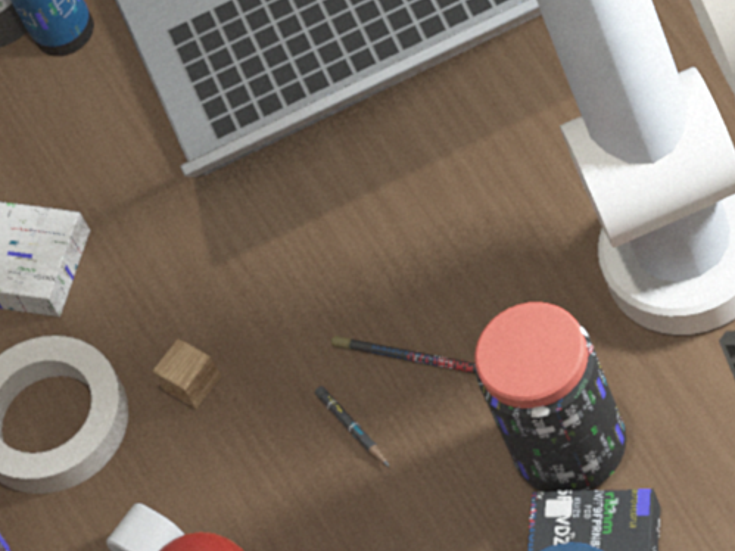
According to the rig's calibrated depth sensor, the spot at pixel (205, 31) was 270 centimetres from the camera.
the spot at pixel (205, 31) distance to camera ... 270 centimetres
